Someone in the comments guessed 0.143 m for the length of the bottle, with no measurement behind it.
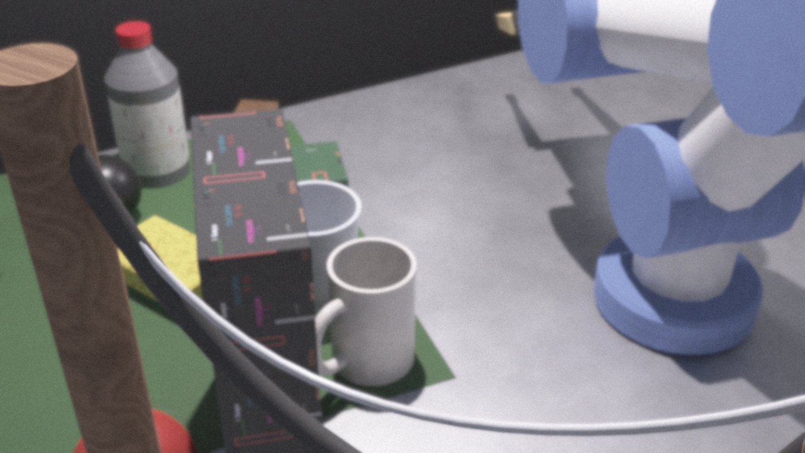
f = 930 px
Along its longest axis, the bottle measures 0.164 m.
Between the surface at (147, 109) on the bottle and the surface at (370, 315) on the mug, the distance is 0.349 m.
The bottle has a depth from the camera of 0.884 m.
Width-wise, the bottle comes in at 0.066 m.
